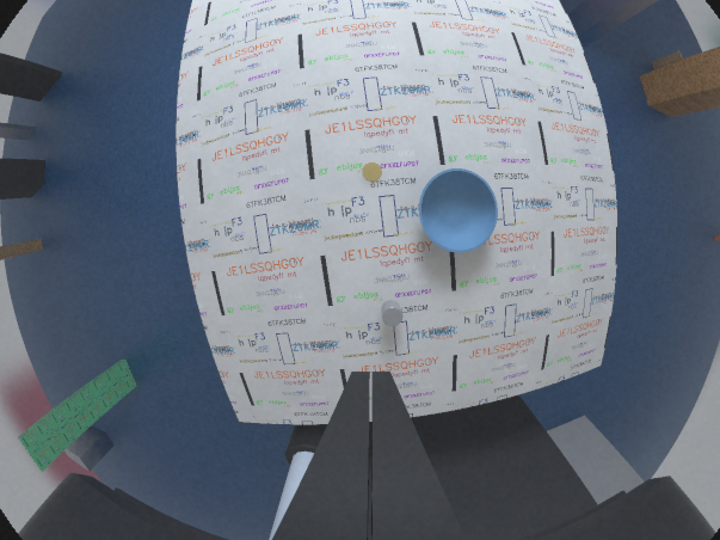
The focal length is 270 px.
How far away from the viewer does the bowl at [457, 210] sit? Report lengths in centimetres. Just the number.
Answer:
32.6
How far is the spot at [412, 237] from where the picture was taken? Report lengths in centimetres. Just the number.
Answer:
33.9
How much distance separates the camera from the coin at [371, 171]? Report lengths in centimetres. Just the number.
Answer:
32.3
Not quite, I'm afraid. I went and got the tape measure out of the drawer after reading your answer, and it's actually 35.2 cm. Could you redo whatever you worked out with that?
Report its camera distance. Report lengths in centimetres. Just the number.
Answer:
35.2
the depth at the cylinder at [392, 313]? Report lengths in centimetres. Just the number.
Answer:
35.7
